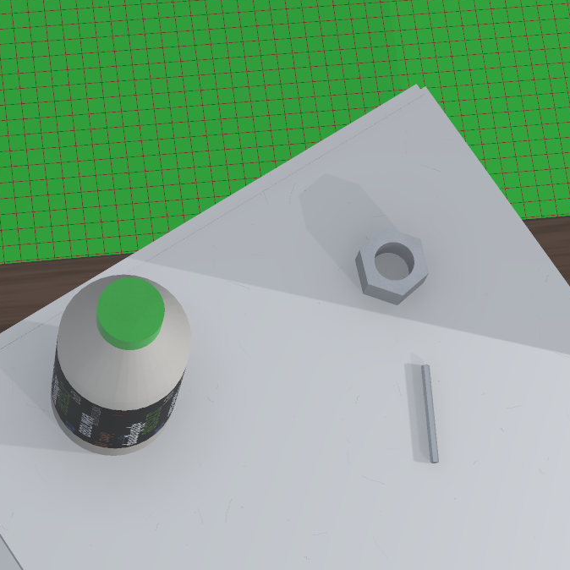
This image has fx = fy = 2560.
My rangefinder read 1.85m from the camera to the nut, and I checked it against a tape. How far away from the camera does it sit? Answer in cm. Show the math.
Depth = 185.0 cm (given)
There's nothing to calculate: the depth is 185.0 cm.
